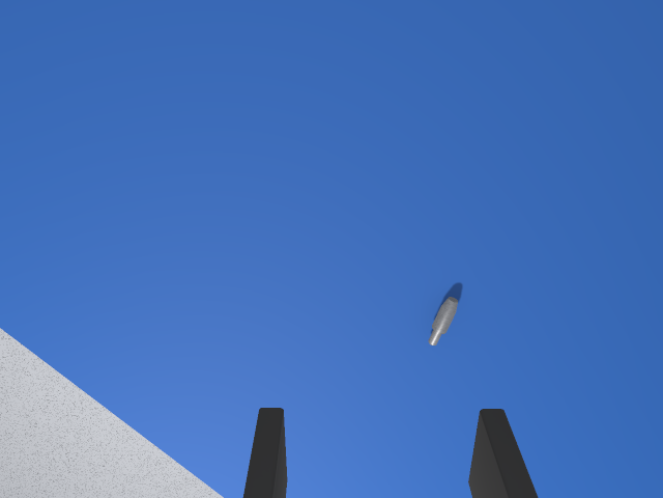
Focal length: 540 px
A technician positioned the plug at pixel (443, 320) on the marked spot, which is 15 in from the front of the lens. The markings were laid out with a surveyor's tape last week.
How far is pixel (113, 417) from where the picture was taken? Around 68.7 in
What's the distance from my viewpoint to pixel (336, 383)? Around 16.5 in
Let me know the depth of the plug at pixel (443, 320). 15 in
